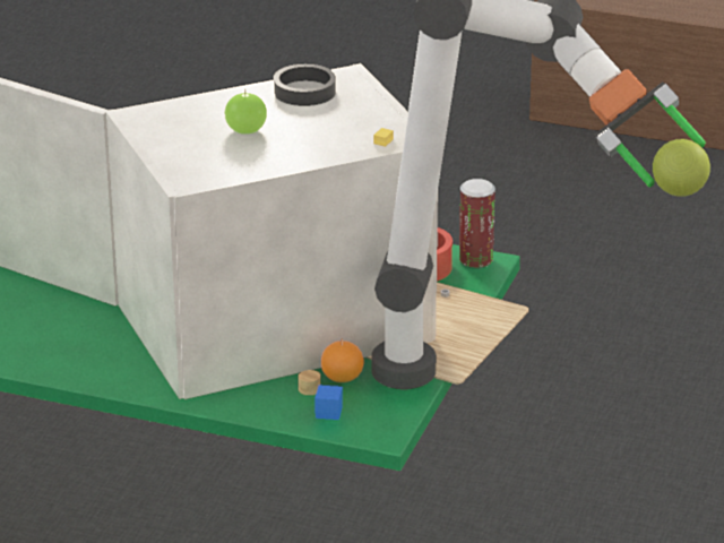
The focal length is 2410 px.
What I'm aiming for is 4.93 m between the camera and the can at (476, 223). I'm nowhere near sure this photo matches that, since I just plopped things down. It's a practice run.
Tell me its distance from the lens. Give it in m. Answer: 3.7
